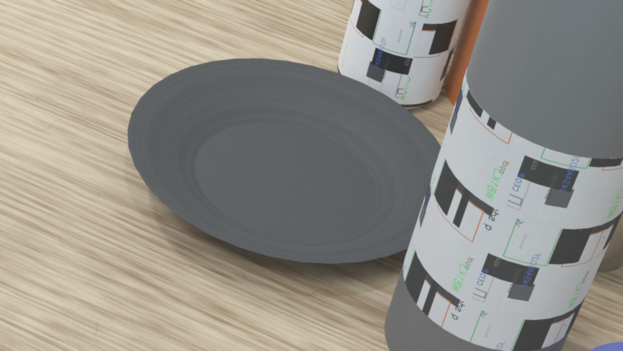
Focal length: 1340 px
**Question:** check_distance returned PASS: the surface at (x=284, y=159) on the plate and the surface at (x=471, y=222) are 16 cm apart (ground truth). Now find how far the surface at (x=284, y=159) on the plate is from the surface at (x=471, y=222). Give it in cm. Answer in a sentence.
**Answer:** The segment joining the surface at (x=284, y=159) on the plate and the surface at (x=471, y=222) has a length of 16 cm.

